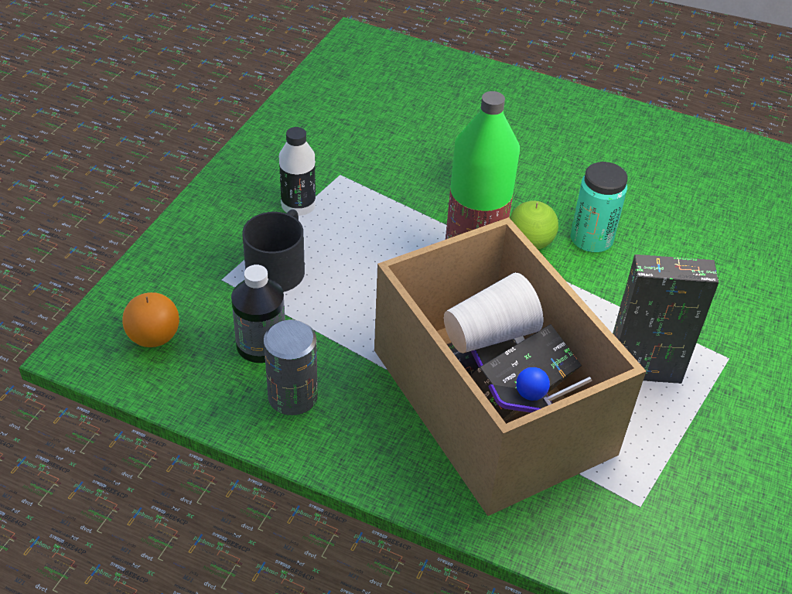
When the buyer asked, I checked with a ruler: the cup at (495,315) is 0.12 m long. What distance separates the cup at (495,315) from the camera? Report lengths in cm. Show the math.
Actual span = 12.0 cm (from the question)
Edge pixels: (450, 339), (537, 296)
Apparent span = √((537 - 450)² + (339 - 296)²) = 97 px
Focal length ≈ 1070 px
Distance from the camera = focal length · actual span / apparent span = 1070 · 12.0 / 97 = 132.4 cm
